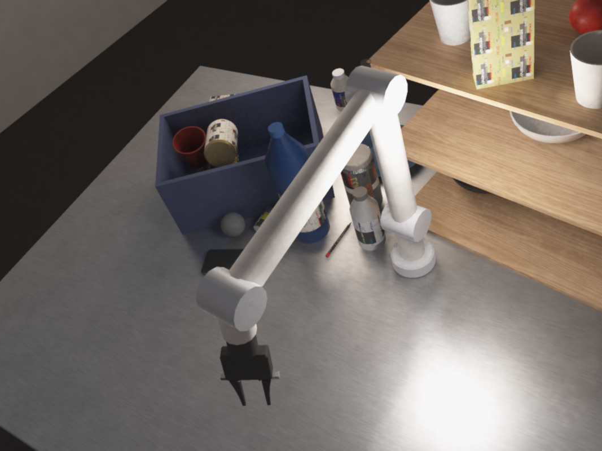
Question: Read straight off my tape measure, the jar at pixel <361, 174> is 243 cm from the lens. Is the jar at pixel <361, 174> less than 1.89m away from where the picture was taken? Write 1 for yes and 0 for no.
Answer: 0

